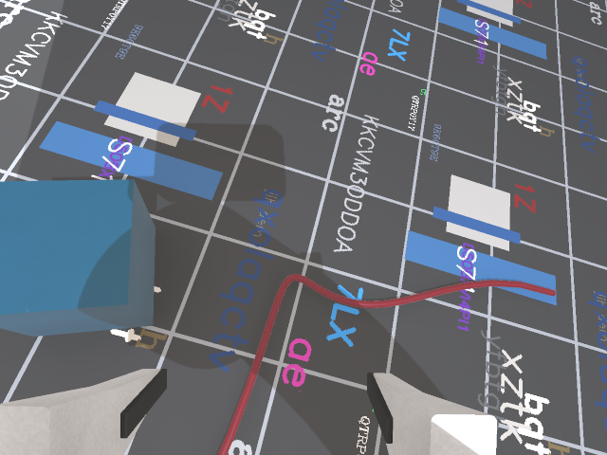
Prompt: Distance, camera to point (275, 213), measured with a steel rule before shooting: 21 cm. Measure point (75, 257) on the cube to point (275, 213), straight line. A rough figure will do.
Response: 10 cm.

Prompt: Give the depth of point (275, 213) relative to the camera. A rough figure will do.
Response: 21 cm.

